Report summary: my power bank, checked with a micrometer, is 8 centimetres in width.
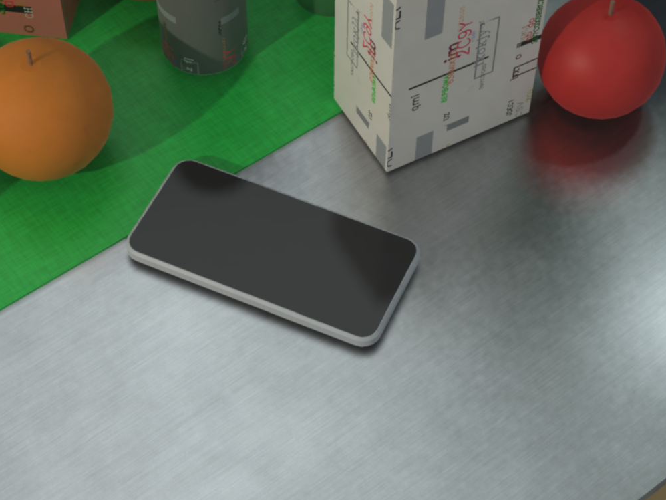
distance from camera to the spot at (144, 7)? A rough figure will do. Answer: approximately 101 centimetres
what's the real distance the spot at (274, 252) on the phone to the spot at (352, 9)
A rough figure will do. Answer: approximately 14 centimetres
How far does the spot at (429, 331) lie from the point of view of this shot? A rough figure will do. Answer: approximately 87 centimetres
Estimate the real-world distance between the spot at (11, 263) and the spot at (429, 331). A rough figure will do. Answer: approximately 23 centimetres
